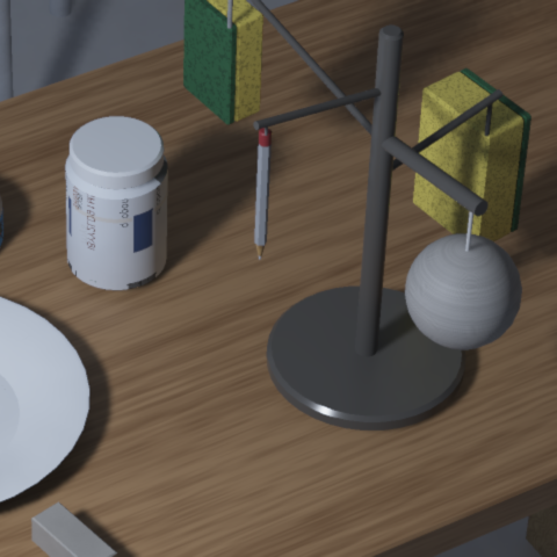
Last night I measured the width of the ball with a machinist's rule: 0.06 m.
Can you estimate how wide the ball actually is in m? 0.06
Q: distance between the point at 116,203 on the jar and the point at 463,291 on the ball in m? 0.23
